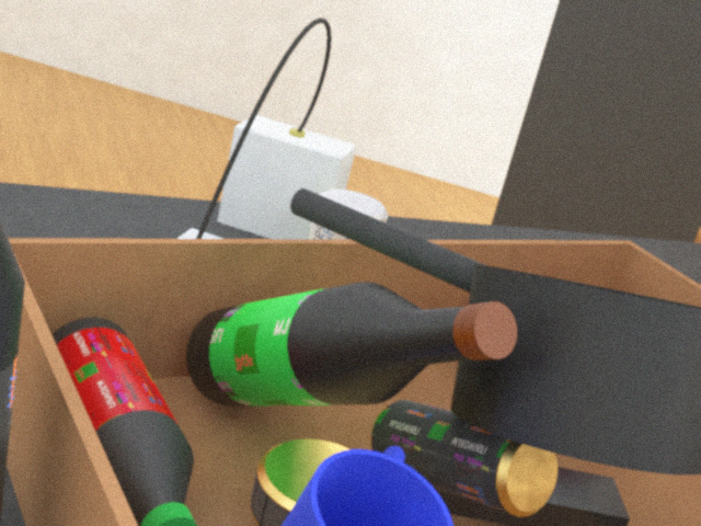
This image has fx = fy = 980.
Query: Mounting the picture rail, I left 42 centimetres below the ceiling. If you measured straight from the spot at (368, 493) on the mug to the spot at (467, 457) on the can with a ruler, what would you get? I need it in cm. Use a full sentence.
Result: The Euclidean distance from the spot at (368, 493) on the mug to the spot at (467, 457) on the can measures 11 centimetres.
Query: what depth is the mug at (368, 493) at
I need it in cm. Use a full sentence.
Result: The distance from the camera to the mug at (368, 493) is 52.5 centimetres.
